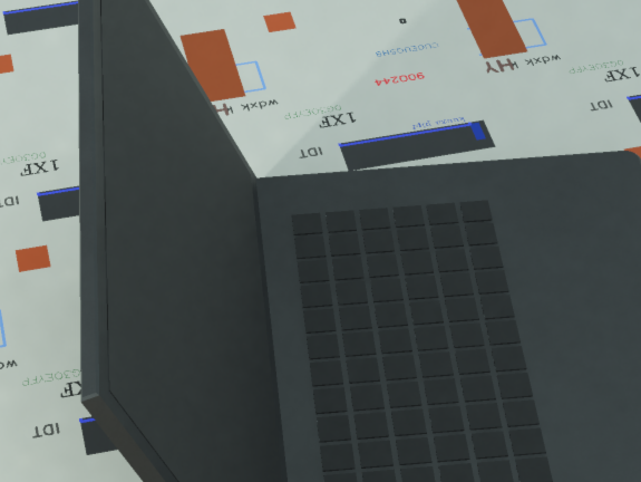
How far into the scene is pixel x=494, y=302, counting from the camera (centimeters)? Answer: 105.9 centimetres
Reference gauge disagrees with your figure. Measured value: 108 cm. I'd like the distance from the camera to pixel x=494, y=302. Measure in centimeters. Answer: 108 centimetres
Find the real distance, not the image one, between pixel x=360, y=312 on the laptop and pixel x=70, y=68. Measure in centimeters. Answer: 29.5 centimetres
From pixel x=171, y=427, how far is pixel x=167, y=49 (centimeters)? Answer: 28.8 centimetres
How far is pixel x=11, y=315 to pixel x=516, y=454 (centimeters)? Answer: 29.4 centimetres
